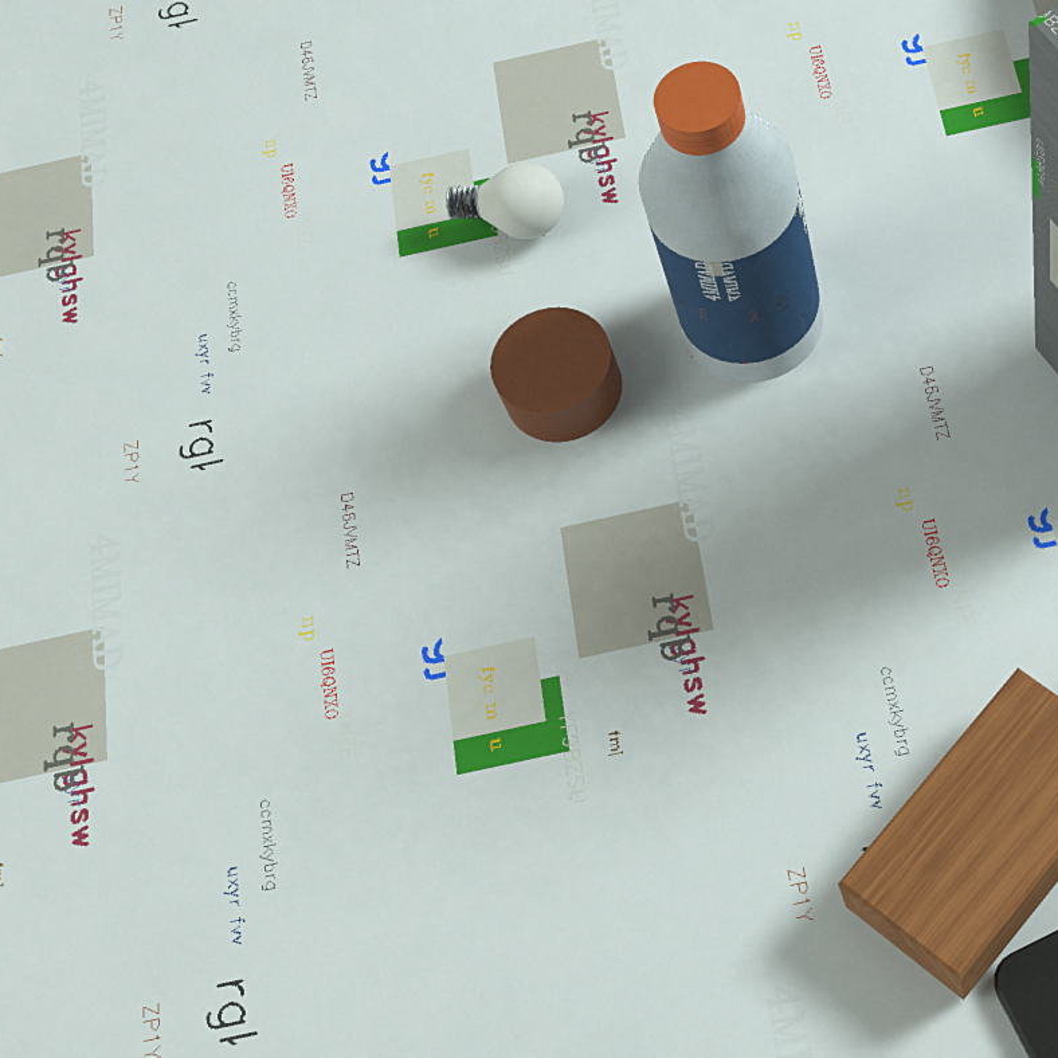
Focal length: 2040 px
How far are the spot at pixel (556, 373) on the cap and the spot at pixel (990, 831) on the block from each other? ~9.9 inches
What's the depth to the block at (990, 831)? ~26.9 inches
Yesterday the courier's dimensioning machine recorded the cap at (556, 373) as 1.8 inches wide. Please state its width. 1.8 inches
